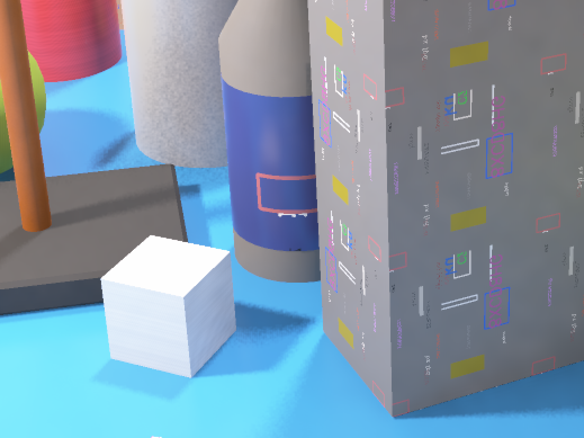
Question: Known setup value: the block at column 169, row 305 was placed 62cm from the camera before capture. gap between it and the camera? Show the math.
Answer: Distance = 62.0 cm (given)
No estimate is needed, so the answer is 62.0 cm.
